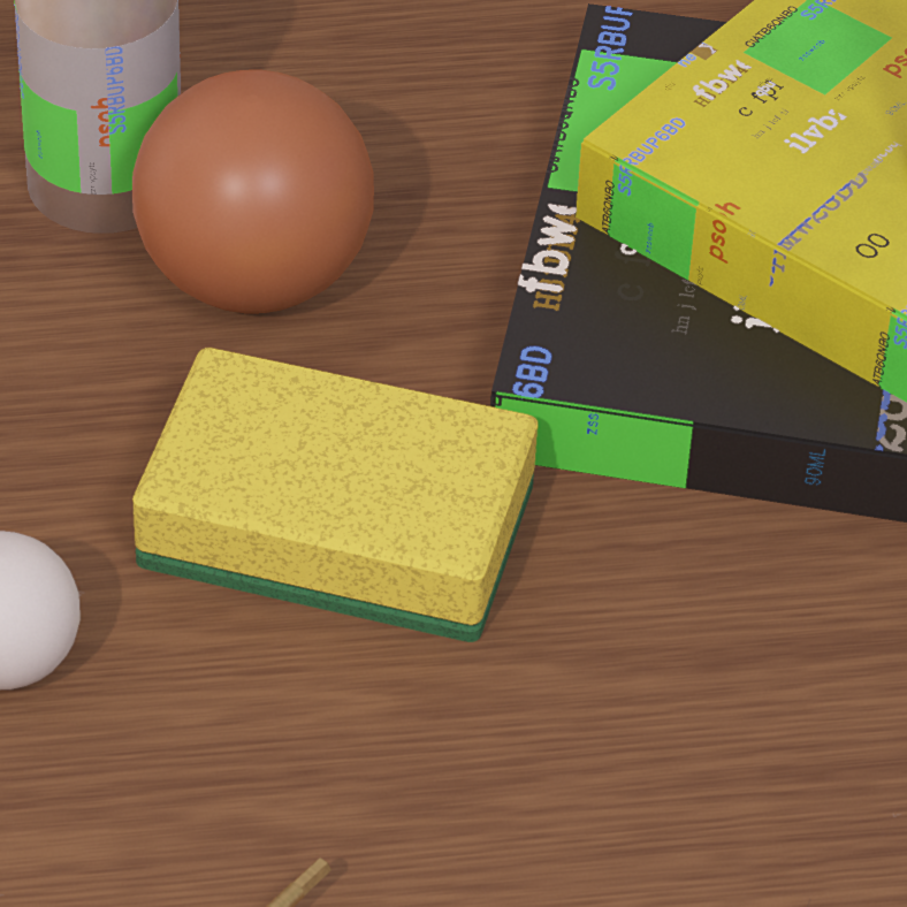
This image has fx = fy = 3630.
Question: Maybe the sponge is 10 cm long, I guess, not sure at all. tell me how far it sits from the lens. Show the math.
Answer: Actual size: about 9.6 cm
Edges: (154, 451), (516, 532)
Size in pixels = sqrt((516 - 154)^2 + (532 - 451)^2) = 371 px
Distance from the camera = focal length * actual size / size in pixels = 3630 * 9.6 / 371 = 93.9 cm
